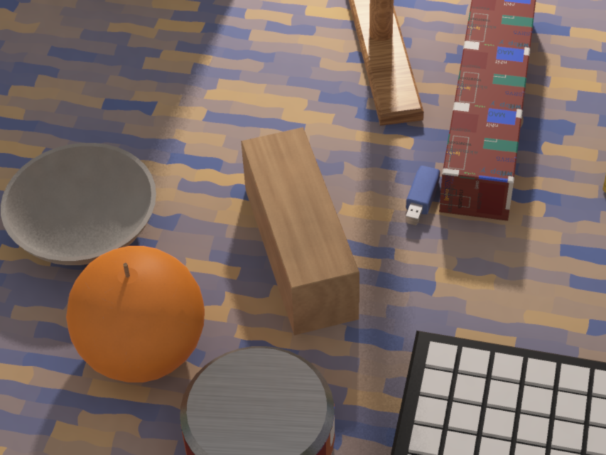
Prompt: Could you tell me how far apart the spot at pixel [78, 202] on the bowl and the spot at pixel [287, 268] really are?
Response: 171 millimetres

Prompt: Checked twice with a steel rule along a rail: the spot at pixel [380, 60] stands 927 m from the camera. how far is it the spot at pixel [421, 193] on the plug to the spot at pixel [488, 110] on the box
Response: 70 millimetres

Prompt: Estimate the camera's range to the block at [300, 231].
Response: 785 millimetres

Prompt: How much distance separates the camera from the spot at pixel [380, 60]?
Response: 927 m can't be right. It looks like about 927 millimetres.

